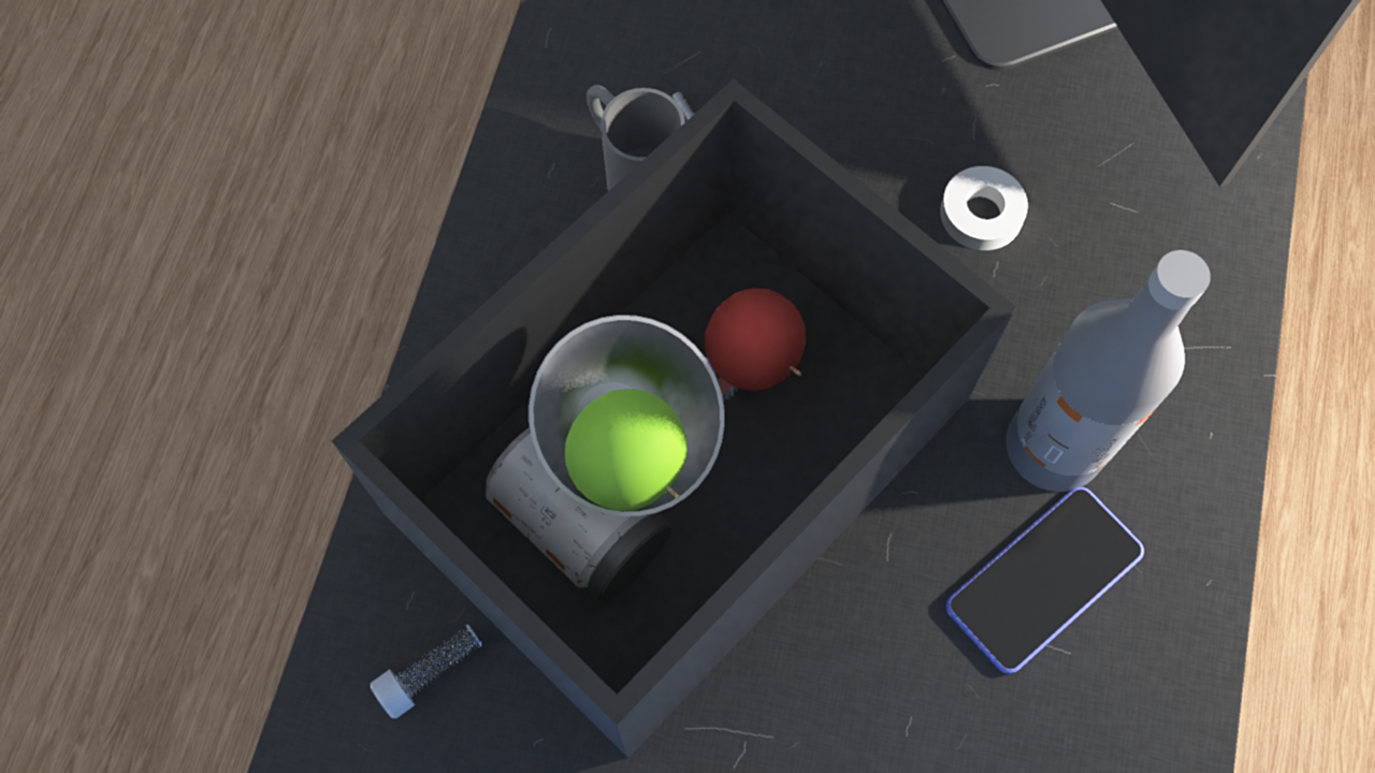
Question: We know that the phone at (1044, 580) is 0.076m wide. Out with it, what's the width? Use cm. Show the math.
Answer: Actual size ≈ 7.6 cm (from the question)
Answer: 7.6 cm
